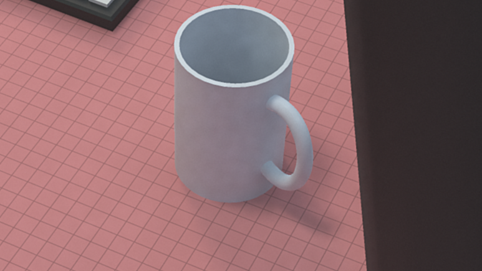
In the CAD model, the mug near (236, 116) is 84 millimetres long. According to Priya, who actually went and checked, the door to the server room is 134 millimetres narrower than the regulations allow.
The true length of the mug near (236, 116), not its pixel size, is 84 millimetres.
